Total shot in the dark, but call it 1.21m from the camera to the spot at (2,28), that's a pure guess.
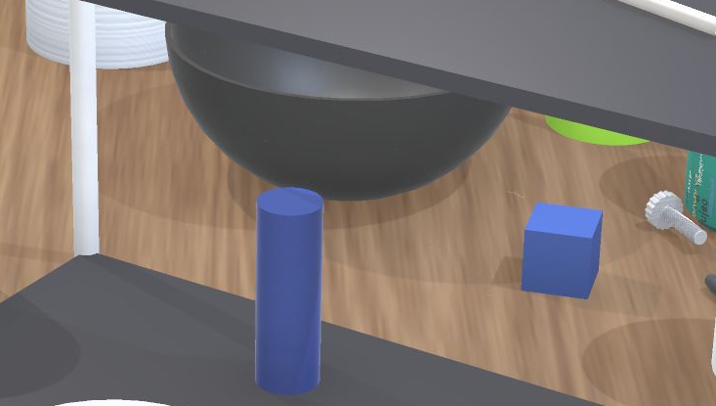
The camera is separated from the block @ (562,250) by 1.23m.
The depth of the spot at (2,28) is 1.54m.
